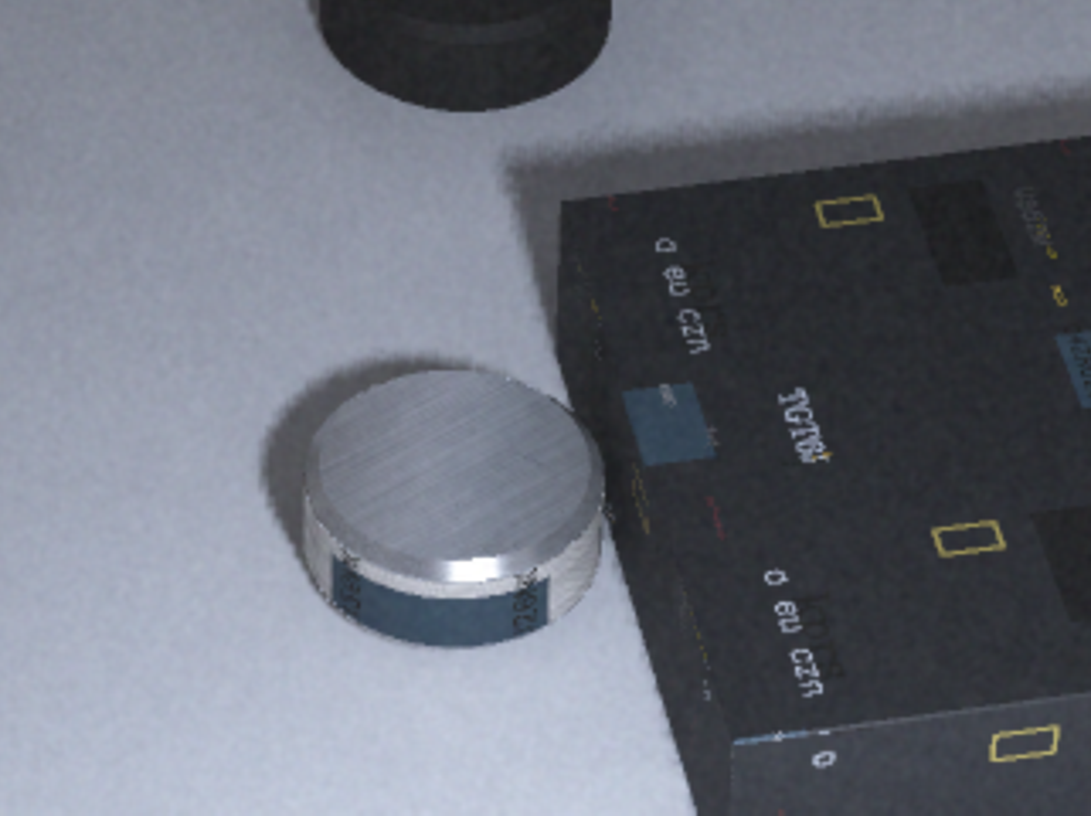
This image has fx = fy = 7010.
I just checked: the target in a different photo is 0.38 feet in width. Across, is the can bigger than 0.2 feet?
Yes
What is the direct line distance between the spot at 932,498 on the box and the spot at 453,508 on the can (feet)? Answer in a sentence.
As the crow flies, the spot at 932,498 on the box to the spot at 453,508 on the can is 0.4 feet.
